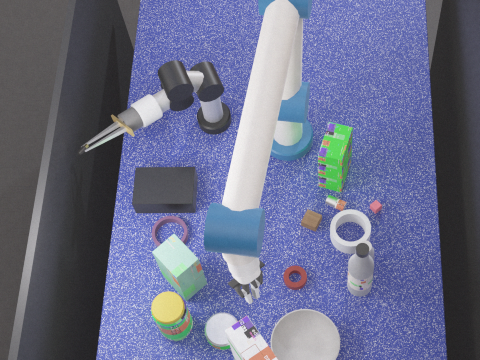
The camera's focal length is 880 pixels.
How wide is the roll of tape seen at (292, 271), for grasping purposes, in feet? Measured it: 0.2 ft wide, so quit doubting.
0.2
